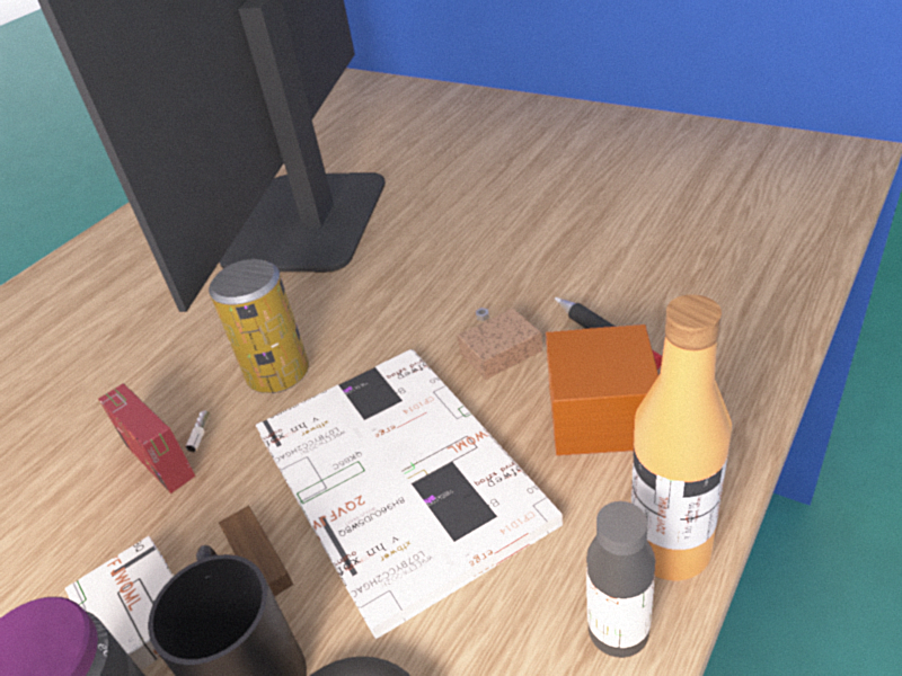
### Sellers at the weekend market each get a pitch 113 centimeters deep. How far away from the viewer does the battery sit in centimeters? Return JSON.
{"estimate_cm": 74}

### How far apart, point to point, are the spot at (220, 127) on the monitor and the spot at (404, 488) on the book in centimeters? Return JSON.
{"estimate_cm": 41}

